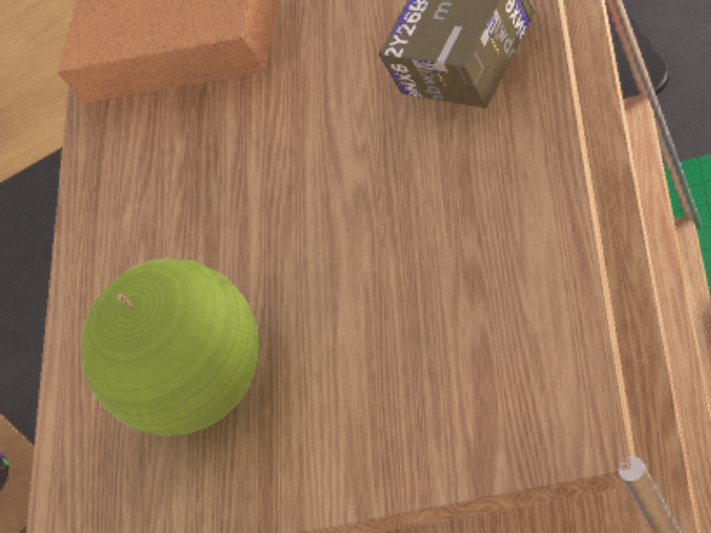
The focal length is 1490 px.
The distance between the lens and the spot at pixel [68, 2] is 2835 millimeters.
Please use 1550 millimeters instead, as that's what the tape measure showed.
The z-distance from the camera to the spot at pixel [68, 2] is 1550 millimeters.
